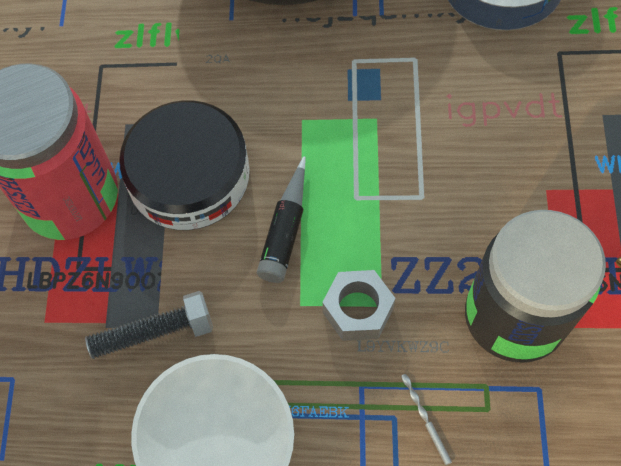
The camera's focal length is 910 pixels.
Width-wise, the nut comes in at 4.3 centimeters.
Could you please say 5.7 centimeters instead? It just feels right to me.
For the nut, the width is 4.3 centimeters.
